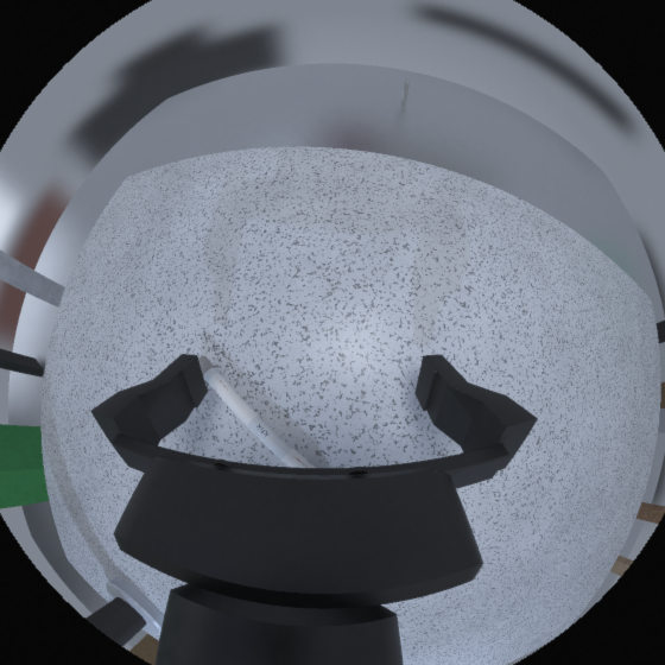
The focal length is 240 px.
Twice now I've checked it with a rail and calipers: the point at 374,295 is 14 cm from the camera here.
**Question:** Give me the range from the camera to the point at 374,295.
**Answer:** 14 cm from the camera.

